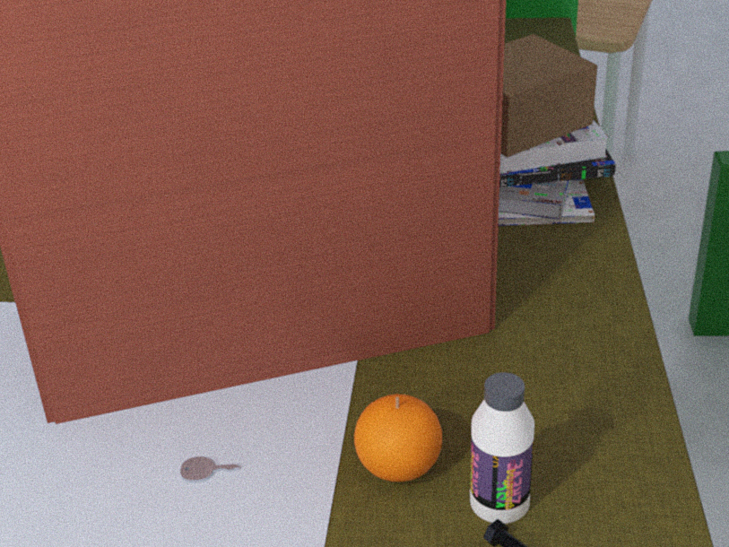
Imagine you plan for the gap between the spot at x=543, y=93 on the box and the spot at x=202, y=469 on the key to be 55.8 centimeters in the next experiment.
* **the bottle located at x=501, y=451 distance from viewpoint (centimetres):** 85.9
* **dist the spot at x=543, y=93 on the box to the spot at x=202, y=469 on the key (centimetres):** 55.9
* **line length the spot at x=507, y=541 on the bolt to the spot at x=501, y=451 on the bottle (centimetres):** 7.2
